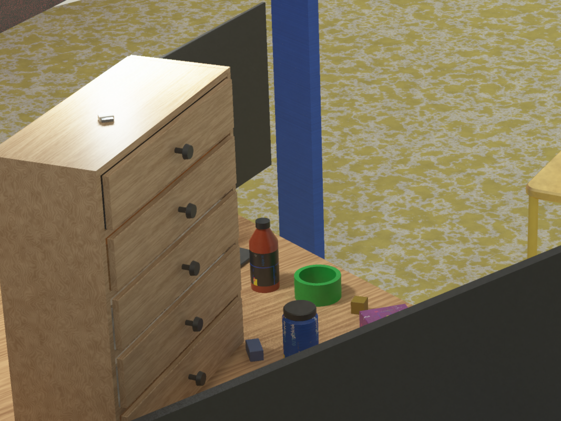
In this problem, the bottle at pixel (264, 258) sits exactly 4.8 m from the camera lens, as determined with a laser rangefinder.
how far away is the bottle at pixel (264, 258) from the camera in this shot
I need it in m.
I'll go with the given 4.8 m.

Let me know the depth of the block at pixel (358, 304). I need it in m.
4.7 m.

